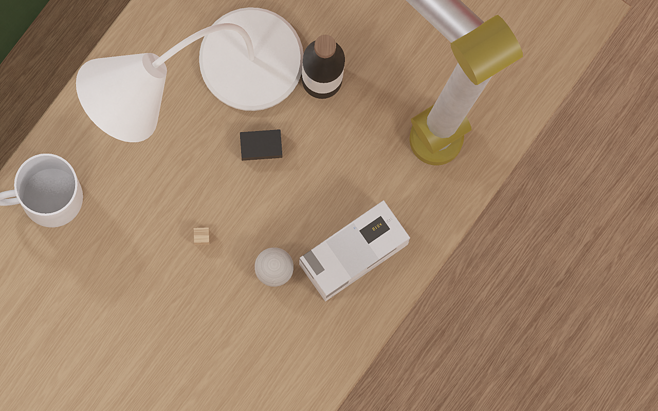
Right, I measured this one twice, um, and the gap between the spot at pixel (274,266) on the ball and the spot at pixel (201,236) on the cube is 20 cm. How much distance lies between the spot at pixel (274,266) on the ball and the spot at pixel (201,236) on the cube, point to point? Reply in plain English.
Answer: It's 20 cm, as stated.
